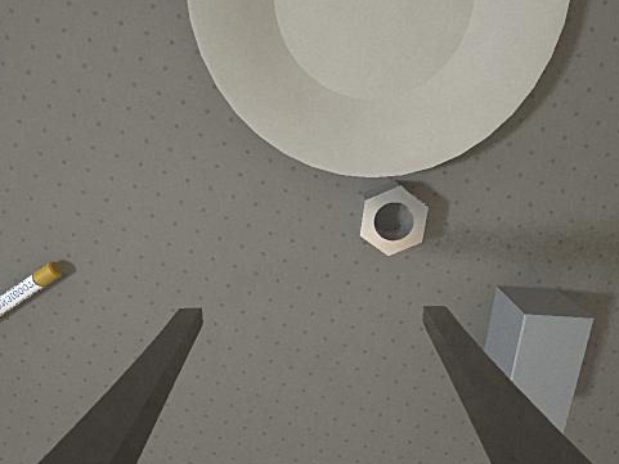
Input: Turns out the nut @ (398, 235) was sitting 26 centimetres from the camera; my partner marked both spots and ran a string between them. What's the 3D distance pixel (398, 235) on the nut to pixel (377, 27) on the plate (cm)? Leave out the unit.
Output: 11.9
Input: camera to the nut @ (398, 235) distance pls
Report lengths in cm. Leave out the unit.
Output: 26
